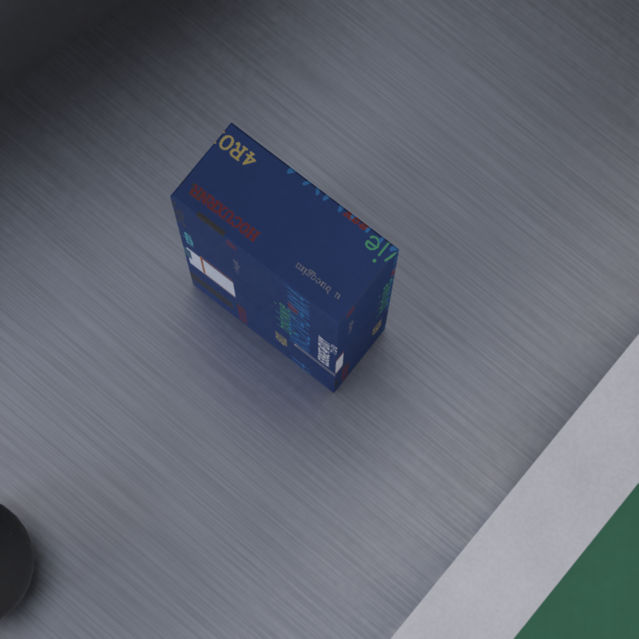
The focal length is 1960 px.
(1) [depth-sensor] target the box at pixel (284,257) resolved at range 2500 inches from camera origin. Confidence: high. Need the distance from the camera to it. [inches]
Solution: I think there's been a mix-up: it looks like 30.5 inches, not 2500 inches.
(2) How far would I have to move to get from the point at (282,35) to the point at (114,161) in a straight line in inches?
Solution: It comes to 4.1 inches.
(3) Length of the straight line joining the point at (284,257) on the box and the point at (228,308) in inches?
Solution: The distance is about 5.9 inches.
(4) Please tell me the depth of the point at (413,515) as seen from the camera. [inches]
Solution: 35.8 inches, roughly.
